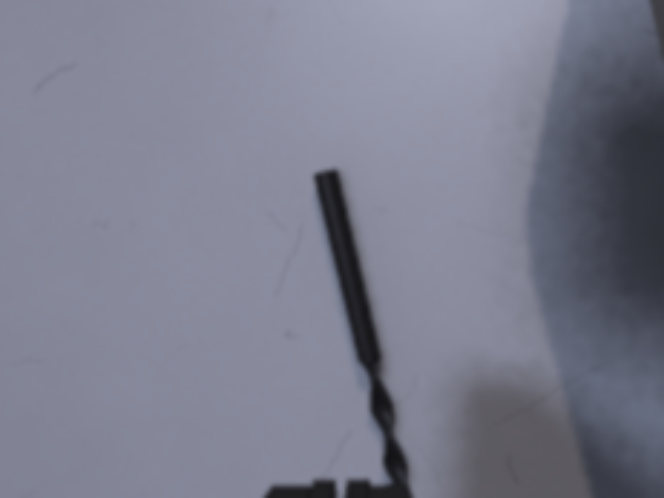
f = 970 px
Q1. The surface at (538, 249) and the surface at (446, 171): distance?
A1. around 1.7 centimeters

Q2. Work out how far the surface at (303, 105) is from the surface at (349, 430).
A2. around 4.9 centimeters

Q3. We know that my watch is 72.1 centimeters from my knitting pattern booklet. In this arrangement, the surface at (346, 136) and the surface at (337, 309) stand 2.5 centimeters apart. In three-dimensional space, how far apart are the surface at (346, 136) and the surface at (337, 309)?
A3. 2.5 centimeters

